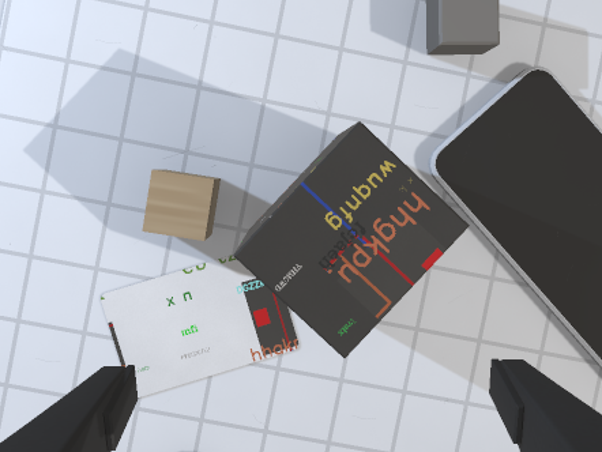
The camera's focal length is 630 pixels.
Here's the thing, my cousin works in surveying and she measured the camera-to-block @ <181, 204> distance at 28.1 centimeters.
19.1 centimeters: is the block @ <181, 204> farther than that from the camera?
yes
